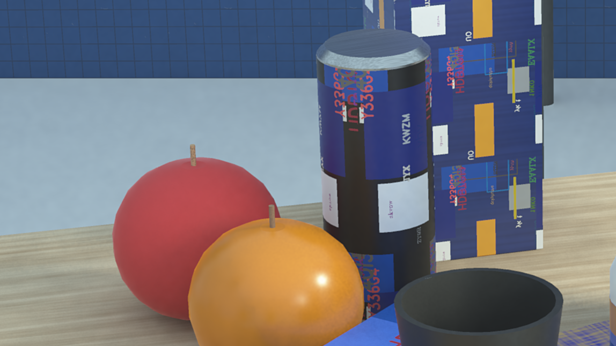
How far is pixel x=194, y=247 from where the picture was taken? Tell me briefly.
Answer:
Pixel x=194, y=247 has a depth from the camera of 1.11 m.
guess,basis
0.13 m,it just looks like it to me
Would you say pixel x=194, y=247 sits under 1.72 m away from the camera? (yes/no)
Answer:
yes
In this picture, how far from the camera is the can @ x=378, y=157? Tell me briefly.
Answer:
Measured from the camera, the can @ x=378, y=157 is 1.1 m away.
